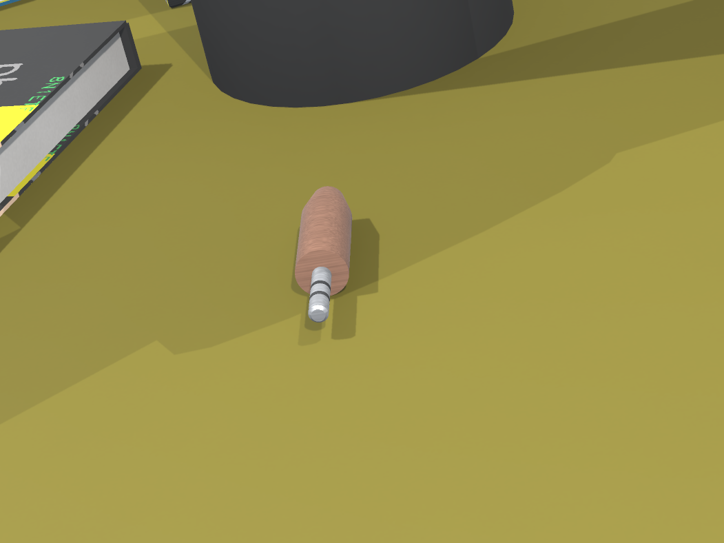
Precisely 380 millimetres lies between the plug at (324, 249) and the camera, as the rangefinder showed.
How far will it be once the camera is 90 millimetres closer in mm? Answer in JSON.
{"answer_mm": 290}
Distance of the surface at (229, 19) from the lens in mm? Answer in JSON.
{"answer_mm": 487}
